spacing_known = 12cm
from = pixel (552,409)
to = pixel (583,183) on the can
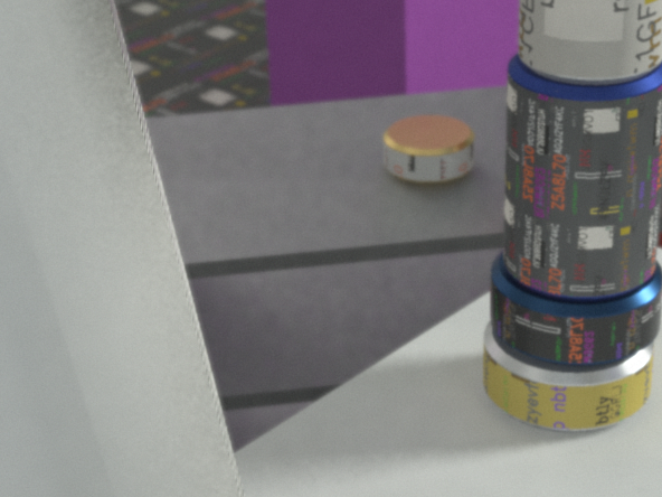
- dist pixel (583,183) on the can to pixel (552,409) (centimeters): 12
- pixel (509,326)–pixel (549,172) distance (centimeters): 9
